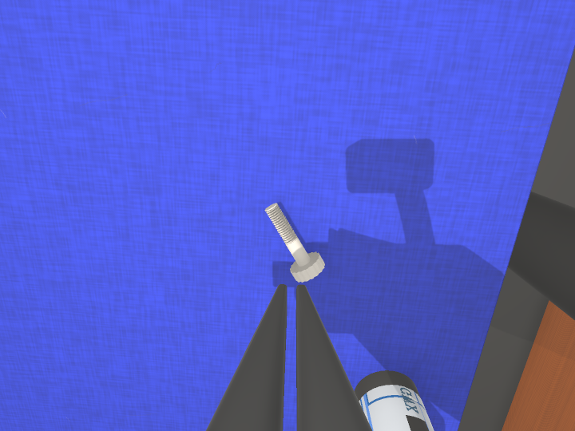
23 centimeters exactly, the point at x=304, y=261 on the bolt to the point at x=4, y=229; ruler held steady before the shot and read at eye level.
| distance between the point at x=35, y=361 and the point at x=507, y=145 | 41.5 centimeters |
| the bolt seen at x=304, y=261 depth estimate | 23 centimeters |
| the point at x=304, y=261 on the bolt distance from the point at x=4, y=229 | 23 centimeters |
